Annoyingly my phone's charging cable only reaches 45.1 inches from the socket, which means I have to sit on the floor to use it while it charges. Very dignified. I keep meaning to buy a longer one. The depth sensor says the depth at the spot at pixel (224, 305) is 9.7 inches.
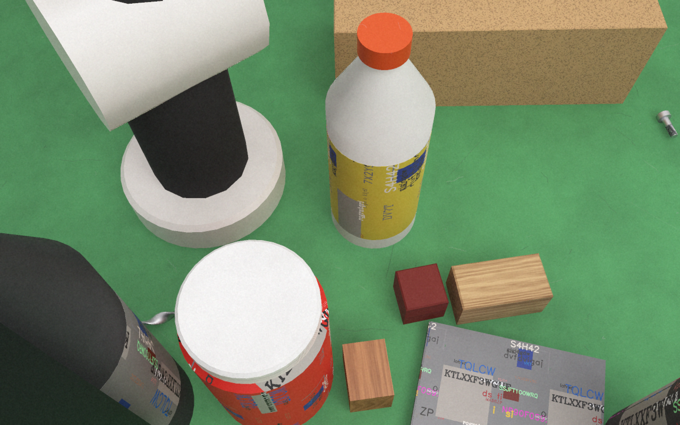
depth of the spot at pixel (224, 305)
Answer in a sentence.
That's 9.7 inches.

